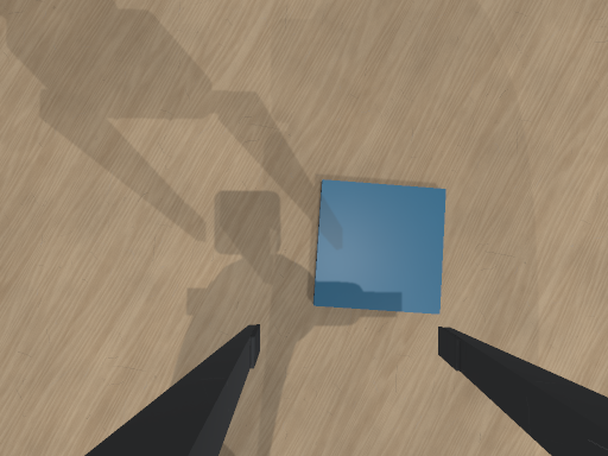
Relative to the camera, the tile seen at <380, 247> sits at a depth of 22 centimetres.
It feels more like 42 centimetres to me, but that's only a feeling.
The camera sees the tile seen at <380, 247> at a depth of 22 centimetres.
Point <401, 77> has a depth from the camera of 24 centimetres.
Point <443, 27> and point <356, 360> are 25 centimetres apart.
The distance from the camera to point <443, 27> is 24 centimetres.
